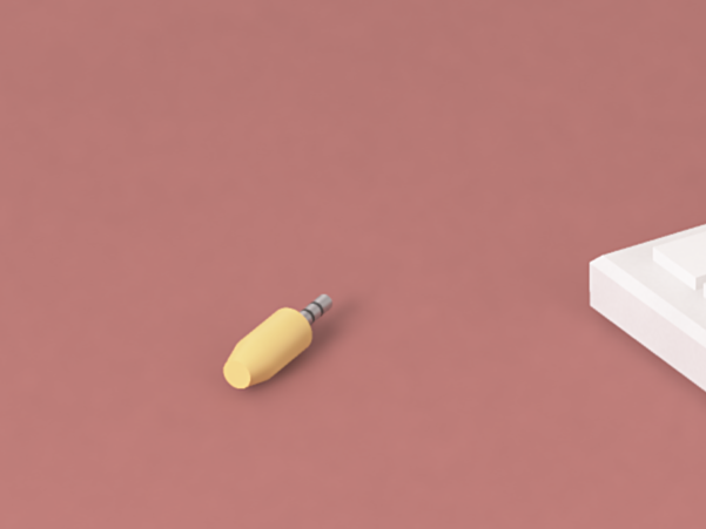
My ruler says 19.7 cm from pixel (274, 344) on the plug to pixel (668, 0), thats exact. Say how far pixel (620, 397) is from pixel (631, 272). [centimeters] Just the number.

3.1

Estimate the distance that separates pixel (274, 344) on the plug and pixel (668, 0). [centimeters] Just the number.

19.7

